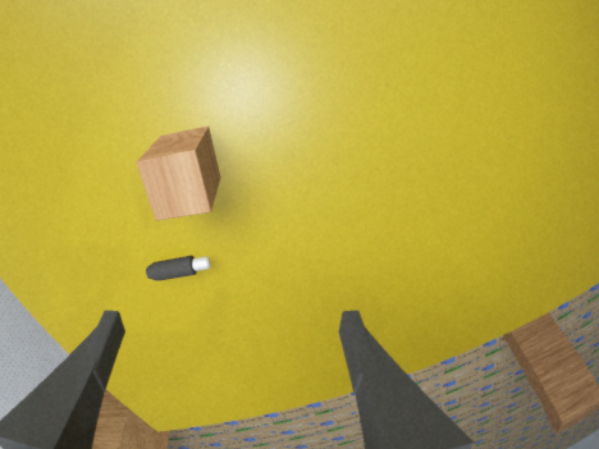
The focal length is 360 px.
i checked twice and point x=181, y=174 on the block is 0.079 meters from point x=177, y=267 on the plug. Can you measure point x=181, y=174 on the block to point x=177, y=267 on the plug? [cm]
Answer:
7.9 centimetres.
